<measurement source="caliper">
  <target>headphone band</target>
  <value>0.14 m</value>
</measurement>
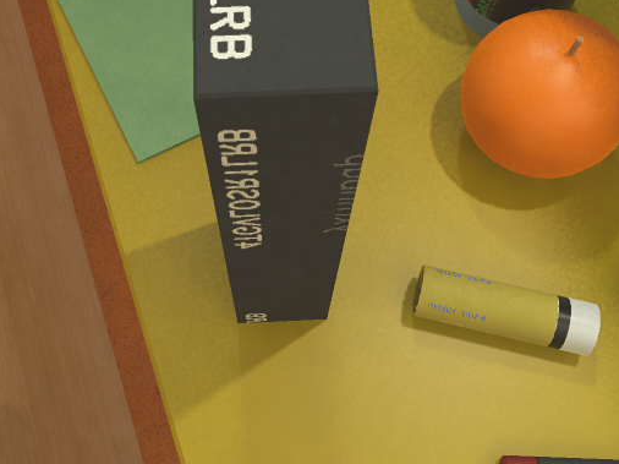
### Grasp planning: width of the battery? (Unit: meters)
0.02 m

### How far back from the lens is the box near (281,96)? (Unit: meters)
0.164 m

